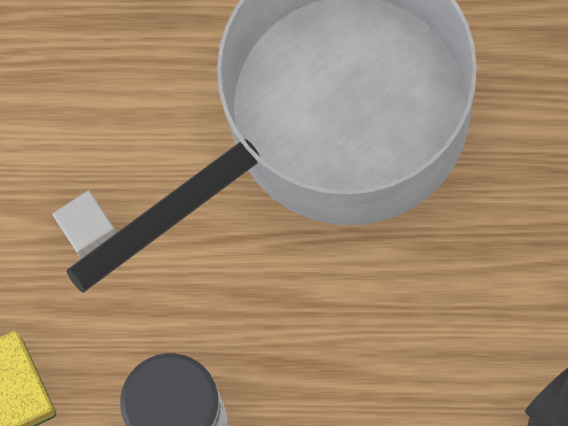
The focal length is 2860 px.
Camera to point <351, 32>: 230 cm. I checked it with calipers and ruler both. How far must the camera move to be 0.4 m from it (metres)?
That comes to 1.9 m.
